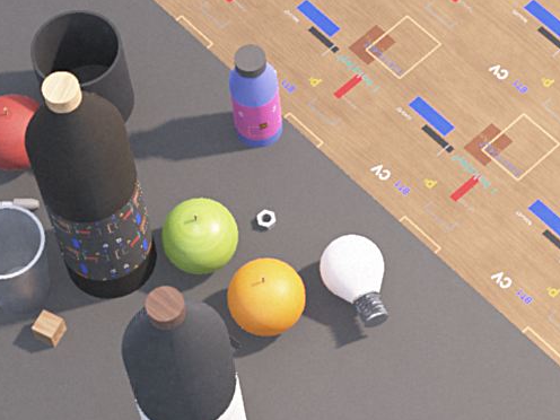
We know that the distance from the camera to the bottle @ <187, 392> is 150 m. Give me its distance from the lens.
150 m can't be right. It looks like about 154 cm.
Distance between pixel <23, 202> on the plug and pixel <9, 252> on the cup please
7 cm
